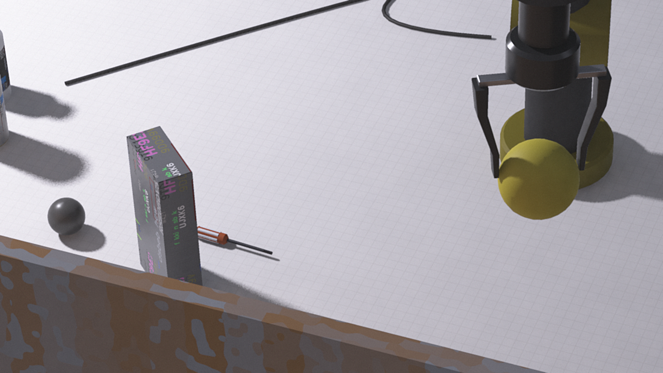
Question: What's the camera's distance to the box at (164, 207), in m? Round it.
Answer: The box at (164, 207) sits about 2.5 m away.

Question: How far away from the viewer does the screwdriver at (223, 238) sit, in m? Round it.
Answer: Close to 2.7 m.

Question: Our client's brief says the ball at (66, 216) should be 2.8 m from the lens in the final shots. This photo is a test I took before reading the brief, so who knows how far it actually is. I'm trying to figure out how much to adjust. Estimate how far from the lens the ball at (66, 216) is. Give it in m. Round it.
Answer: Looks like 2.7 m.

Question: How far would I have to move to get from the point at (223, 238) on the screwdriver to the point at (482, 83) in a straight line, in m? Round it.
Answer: Looks like 0.6 m.

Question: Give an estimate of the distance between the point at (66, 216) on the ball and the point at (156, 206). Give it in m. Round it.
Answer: Looks like 0.2 m.

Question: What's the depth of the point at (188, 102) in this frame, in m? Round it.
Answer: Depth: 2.9 m.

